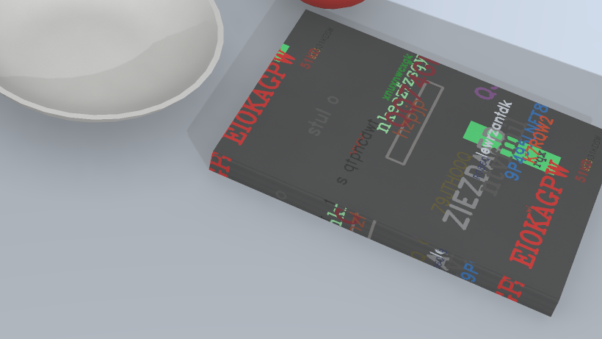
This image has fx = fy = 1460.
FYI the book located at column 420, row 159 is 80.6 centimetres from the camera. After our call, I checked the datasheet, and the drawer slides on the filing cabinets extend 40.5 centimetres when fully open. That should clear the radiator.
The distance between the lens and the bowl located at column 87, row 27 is 84.5 centimetres.
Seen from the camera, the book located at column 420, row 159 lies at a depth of 80.6 centimetres.
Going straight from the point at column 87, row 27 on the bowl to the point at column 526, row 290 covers 29.4 centimetres.
